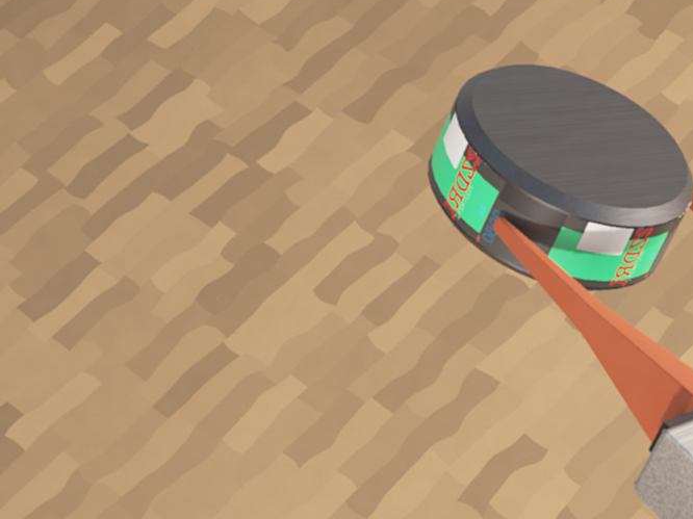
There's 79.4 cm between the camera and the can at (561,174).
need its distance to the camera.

79.4 cm

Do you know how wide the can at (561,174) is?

8.3 cm

